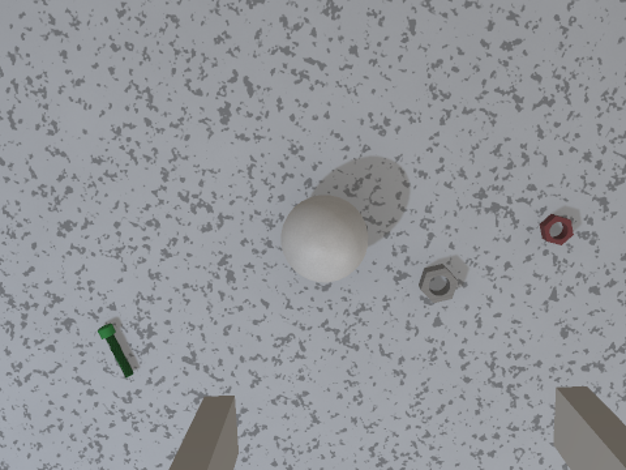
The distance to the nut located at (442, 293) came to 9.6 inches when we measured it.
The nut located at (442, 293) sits 9.6 inches from the camera.
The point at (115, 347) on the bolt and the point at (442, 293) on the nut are 5.9 inches apart.
